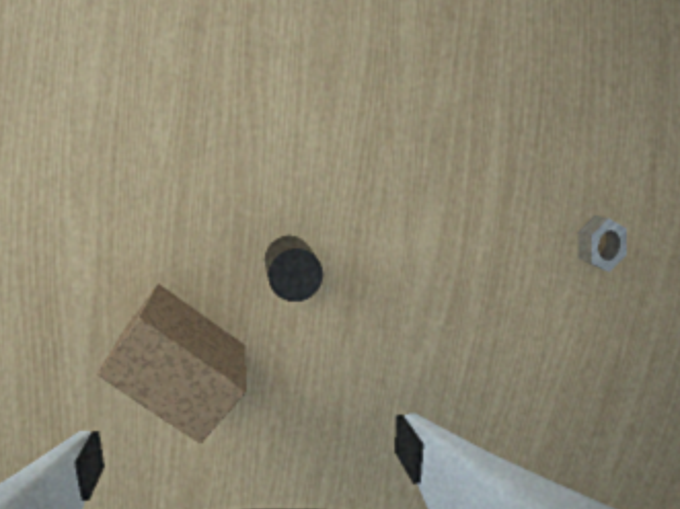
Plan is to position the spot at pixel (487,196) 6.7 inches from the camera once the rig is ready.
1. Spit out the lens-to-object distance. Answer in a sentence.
The distance between the lens and the spot at pixel (487,196) is 13.5 inches.
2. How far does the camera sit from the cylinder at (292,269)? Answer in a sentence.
Along the camera's viewing axis, the cylinder at (292,269) is 11.3 inches out.
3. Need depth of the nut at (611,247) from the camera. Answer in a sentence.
In camera coordinates, the nut at (611,247) has a depth of 14.3 inches.
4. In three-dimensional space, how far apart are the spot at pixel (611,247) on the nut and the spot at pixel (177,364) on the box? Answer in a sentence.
From the spot at pixel (611,247) on the nut to the spot at pixel (177,364) on the box it is 11.7 inches.
